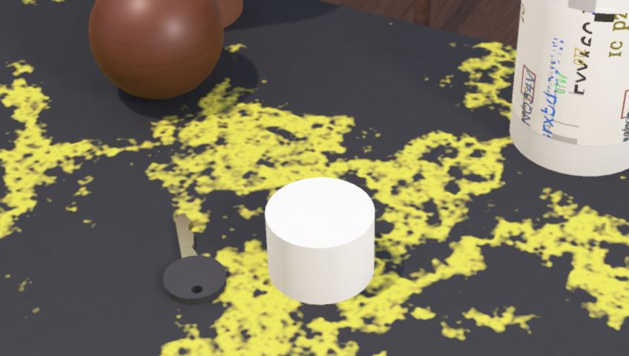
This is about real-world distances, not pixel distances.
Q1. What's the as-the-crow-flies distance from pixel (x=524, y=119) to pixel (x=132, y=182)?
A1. 15.7 centimetres

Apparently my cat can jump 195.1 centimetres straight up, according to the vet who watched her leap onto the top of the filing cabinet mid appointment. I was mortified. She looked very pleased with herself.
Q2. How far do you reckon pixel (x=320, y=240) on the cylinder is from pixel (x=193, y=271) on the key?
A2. 5.3 centimetres

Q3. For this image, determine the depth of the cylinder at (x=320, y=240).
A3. 42.5 centimetres

